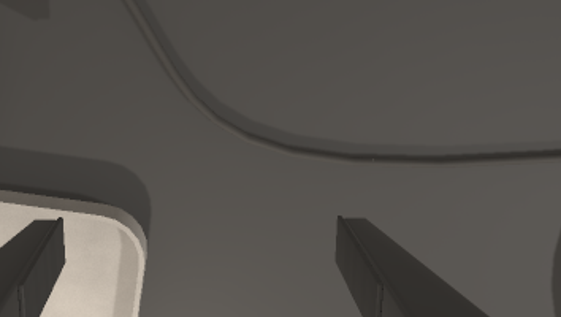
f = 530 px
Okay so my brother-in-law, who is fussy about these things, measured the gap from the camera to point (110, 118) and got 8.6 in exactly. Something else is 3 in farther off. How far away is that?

11.6 in

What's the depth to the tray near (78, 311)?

around 9.6 in

